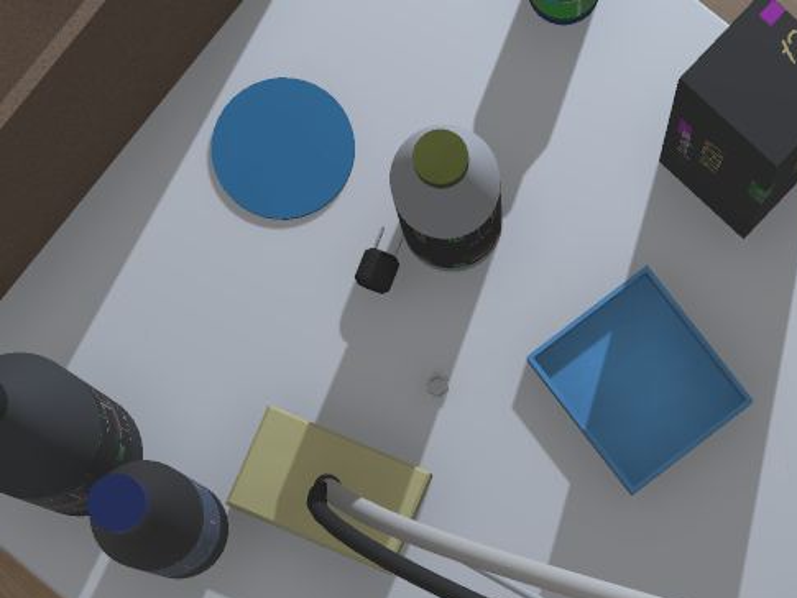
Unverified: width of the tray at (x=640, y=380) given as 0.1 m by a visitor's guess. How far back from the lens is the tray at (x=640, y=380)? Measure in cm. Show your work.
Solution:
Real span ~ 9.2 cm
Edge pixels: (579, 426), (698, 333)
Apparent span = sqrt((698 - 579)**2 + (426 - 333)**2) = 151 px
Focal length ~ 2510 px
Distance = focal length * real span / apparent span = 2510 * 9.2 / 151 = 152.9 cm
